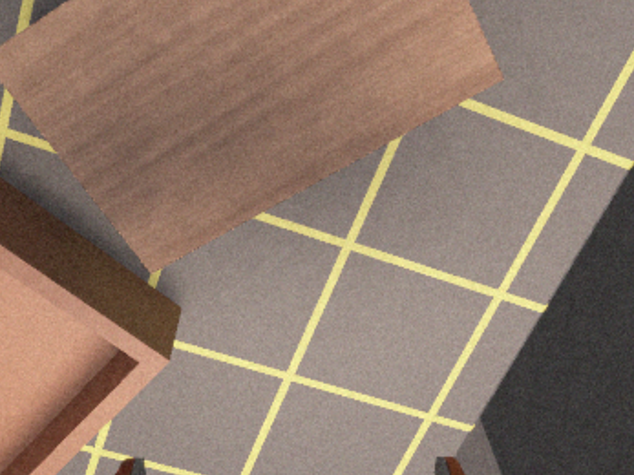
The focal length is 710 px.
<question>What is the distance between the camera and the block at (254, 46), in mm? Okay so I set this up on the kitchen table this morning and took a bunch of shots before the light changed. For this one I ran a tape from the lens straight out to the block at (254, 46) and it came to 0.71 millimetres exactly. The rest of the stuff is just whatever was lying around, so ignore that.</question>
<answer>That 0.71 millimetres doesn't fit this picture. I'd estimate 157 millimetres.</answer>
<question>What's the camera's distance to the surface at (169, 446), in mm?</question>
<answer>247 millimetres.</answer>
